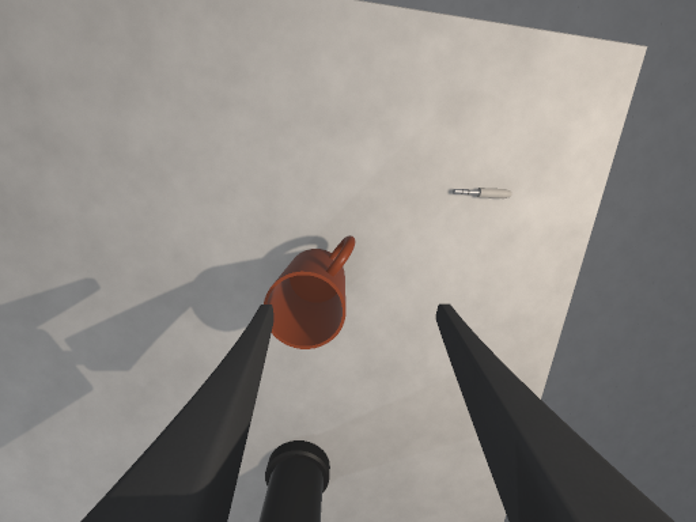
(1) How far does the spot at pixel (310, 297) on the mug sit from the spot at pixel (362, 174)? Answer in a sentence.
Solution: I get 6.3 inches.
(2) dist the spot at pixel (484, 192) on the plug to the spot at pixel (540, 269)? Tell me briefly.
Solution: About 5.1 inches apart.
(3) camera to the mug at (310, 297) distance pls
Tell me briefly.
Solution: Roughly 14.2 inches.
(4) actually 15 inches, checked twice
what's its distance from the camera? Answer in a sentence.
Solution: It's 15 inches away.
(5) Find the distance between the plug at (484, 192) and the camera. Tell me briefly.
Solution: 13.7 inches from the camera.
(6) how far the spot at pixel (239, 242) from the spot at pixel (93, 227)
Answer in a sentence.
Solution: It comes to 7.2 inches.
